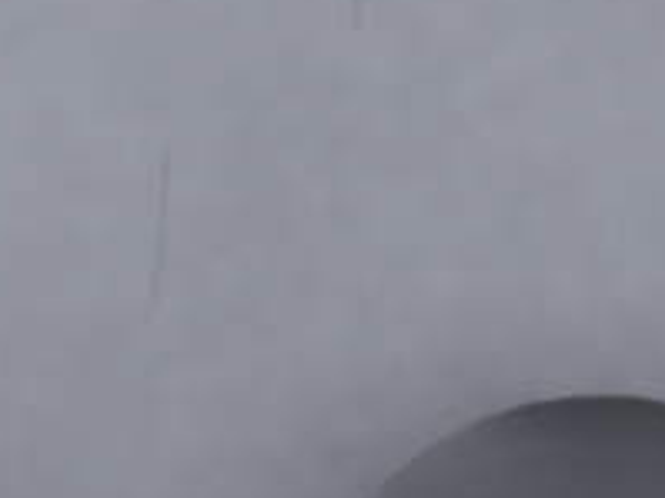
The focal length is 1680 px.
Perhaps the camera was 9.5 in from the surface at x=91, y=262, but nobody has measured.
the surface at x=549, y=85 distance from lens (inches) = 8.6
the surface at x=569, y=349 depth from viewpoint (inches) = 8.6
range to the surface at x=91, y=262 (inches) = 9.2
